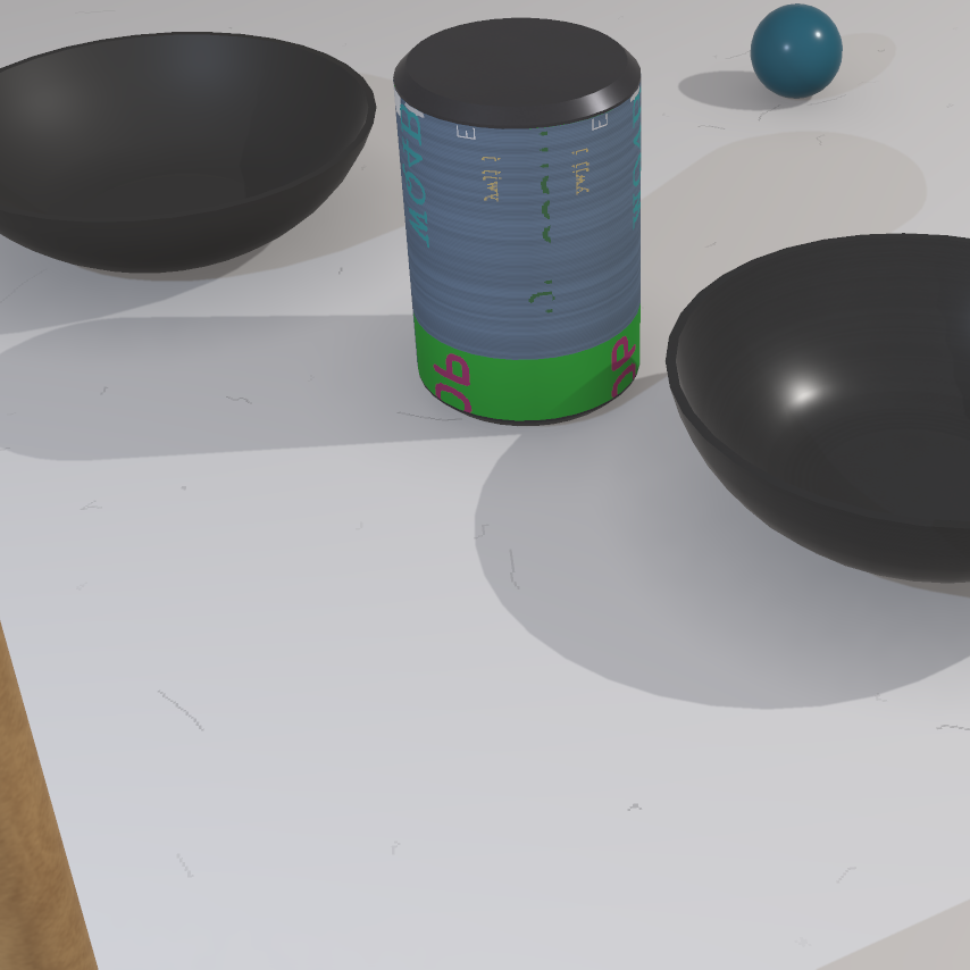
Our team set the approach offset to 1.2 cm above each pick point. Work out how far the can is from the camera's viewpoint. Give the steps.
Actual span ≈ 7.1 cm
Endpoints: (406, 222), (640, 222)
Span in pixels = 640 − 406 = 234 px
Focal length ≈ 1760 px
Depth = focal length × actual span ÷ span in pixels = 1760 × 7.1 ÷ 234 = 53.4 cm
